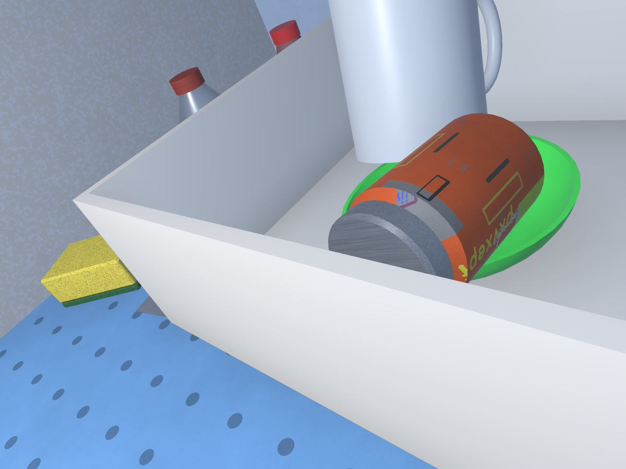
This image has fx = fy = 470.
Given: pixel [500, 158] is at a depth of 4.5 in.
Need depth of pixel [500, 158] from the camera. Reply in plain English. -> In camera coordinates, pixel [500, 158] has a depth of 4.5 in.
